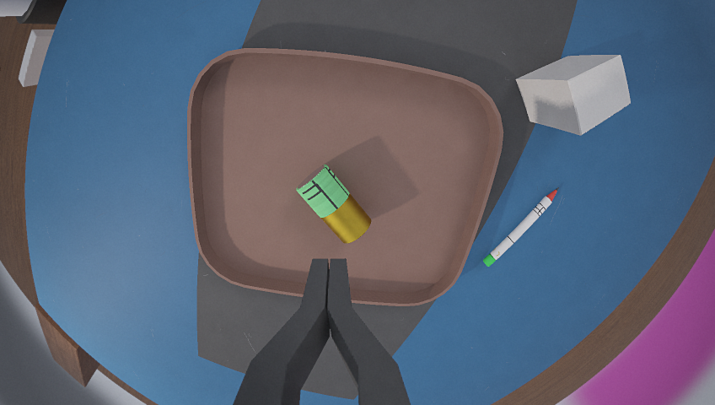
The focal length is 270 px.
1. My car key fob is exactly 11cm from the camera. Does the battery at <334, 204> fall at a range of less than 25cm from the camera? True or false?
True
